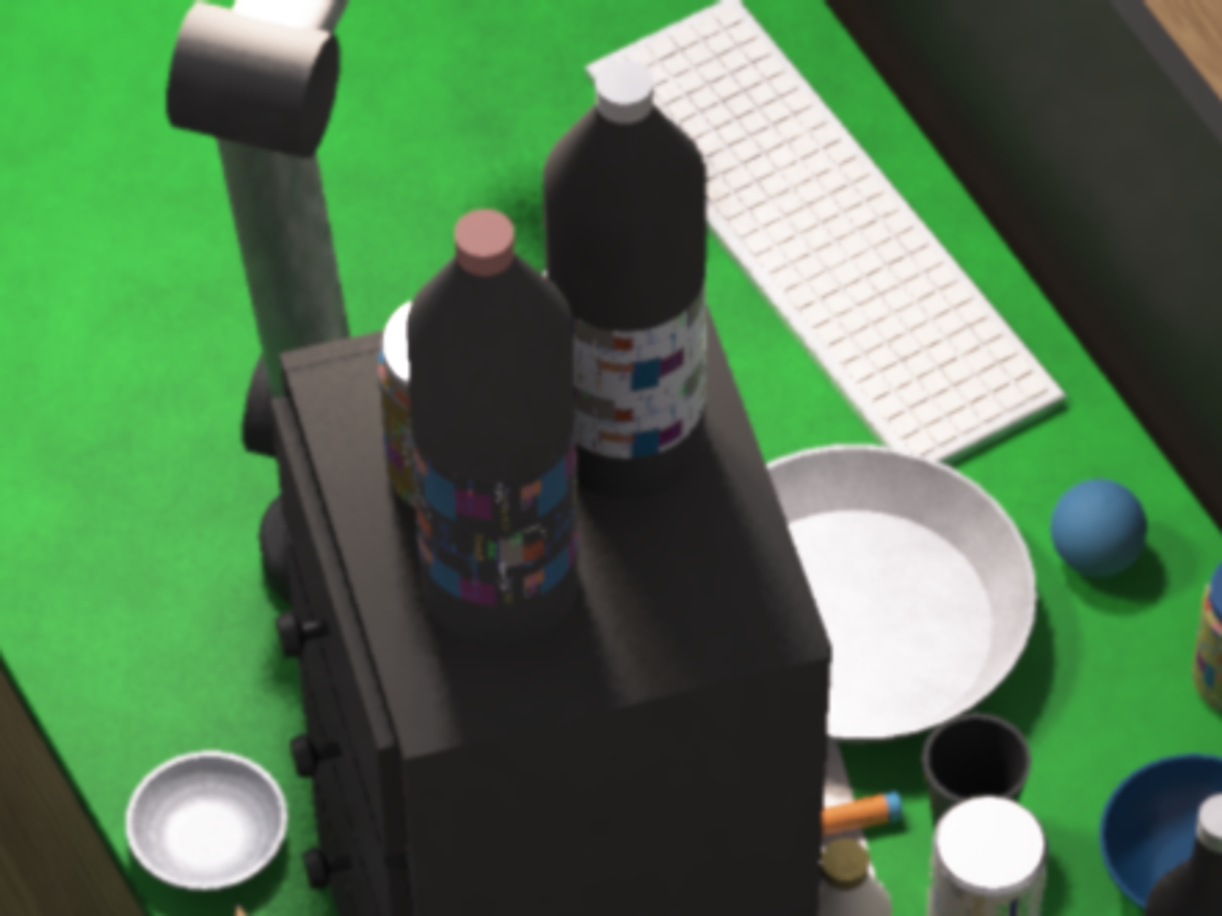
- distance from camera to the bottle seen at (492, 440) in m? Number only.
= 2.61
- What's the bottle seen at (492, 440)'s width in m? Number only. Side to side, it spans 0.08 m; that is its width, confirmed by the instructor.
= 0.08
